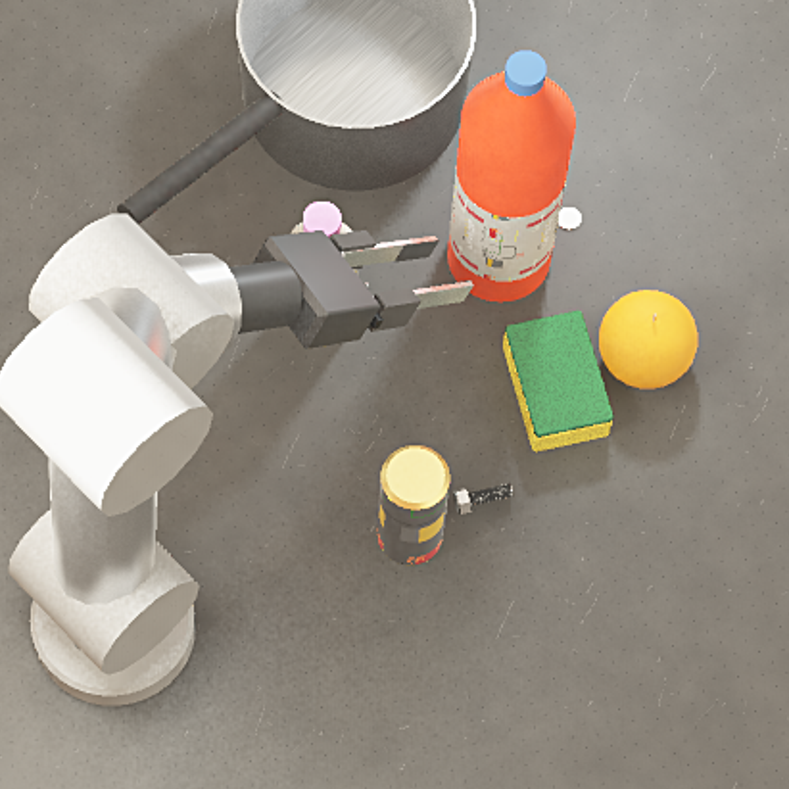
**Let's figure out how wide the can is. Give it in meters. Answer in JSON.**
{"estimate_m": 0.05}

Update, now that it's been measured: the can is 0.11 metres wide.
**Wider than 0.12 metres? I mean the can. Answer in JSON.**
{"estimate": false}

